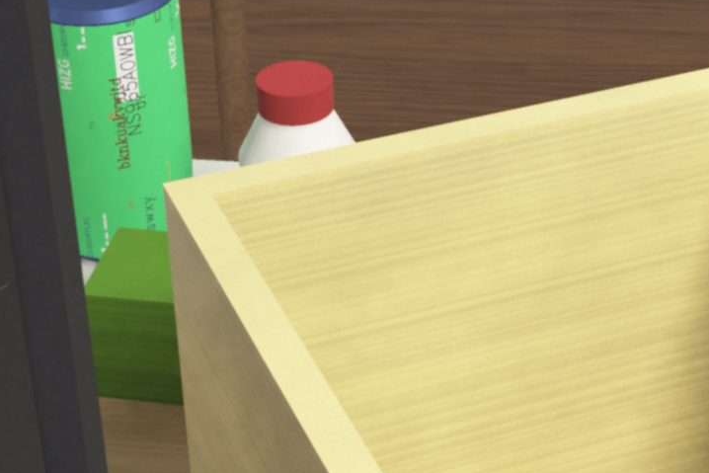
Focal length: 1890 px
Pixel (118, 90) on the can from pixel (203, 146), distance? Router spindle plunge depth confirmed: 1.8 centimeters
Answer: approximately 138.4 centimeters
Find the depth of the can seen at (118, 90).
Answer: approximately 78.1 centimeters
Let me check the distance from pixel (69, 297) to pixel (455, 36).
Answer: approximately 206.3 centimeters
